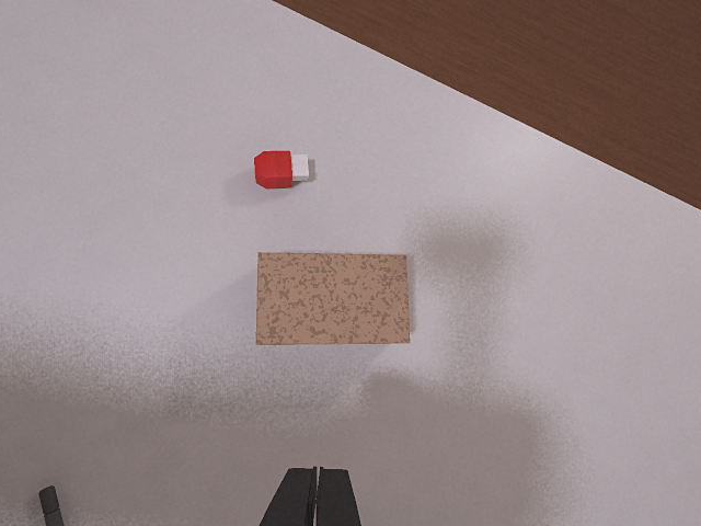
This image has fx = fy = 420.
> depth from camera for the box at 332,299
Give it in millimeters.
218
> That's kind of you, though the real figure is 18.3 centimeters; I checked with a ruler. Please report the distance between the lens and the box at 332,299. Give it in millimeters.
183
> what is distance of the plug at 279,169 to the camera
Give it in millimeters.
207
